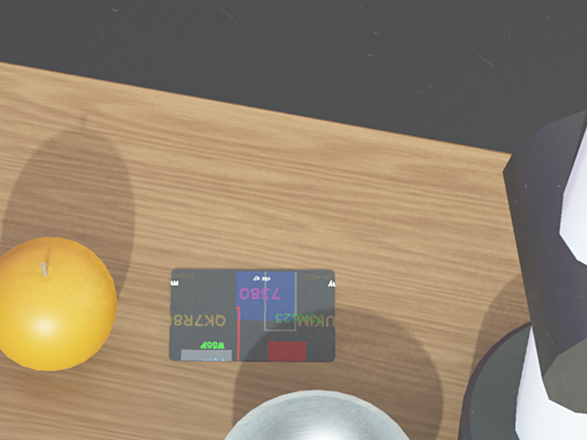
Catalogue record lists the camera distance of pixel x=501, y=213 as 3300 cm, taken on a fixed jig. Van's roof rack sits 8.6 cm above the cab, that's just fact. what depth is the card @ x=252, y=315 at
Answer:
132.1 cm
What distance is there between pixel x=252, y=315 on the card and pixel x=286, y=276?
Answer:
2.9 cm
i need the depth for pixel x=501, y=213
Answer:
It looks closer to 135.5 cm, so I'd double-check that 3300 cm.
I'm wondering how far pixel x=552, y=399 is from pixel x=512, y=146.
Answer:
105.8 cm
